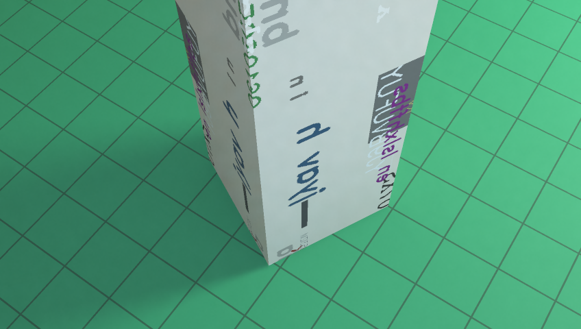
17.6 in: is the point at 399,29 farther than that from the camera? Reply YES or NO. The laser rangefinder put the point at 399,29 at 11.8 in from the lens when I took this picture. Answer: NO.
